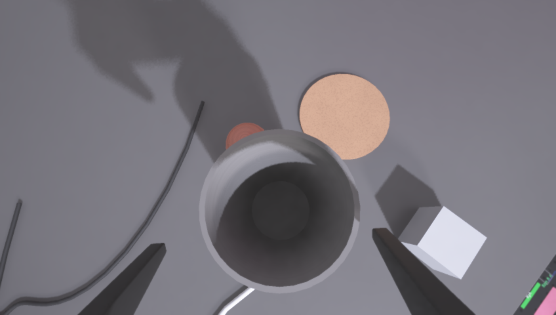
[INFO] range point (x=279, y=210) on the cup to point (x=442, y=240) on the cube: 132mm
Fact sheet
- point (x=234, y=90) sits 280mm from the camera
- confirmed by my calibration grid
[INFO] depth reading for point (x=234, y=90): 280mm
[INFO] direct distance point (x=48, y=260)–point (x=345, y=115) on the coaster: 312mm
